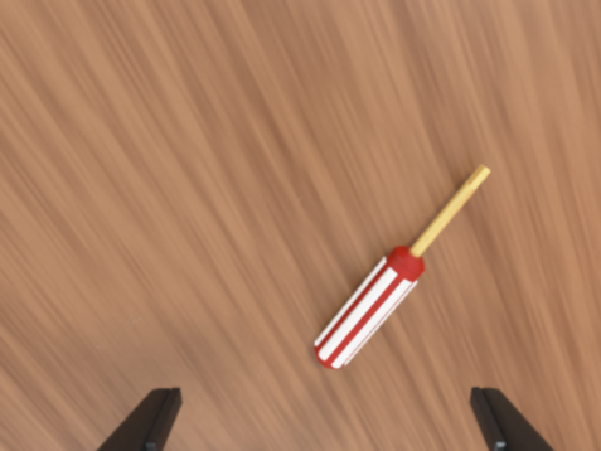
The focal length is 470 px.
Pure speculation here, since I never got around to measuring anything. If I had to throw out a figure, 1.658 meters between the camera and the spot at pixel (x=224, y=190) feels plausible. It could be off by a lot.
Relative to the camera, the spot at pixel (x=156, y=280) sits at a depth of 0.238 meters.
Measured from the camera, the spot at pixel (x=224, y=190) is 0.219 meters away.
